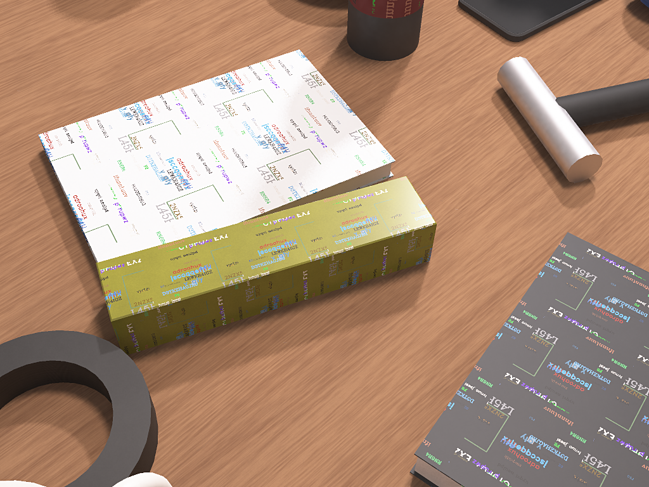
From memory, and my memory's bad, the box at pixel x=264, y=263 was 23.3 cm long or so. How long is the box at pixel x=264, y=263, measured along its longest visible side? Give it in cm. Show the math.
Depth ~ 44.3 cm
Edges: (108, 309), (433, 218)
Size in the image = sqrt((433 - 108)**2 + (309 - 218)**2) = 337 px
Focal length ~ 770 px
Actual size = depth * size in the image / focal length = 44.3 * 337 / 770 = 19.4 cm
